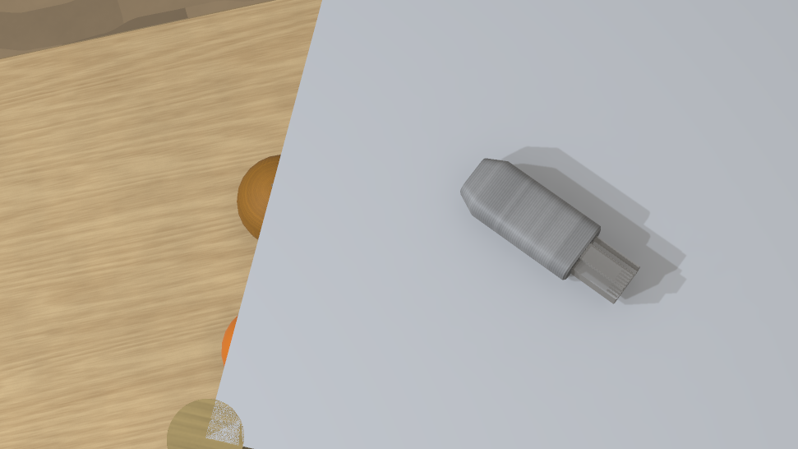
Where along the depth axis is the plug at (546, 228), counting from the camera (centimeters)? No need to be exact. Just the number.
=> 29
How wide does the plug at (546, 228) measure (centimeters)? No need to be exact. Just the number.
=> 2
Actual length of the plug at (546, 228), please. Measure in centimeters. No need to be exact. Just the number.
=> 5
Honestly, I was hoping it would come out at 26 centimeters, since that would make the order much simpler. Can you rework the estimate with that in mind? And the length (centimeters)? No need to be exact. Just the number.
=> 5
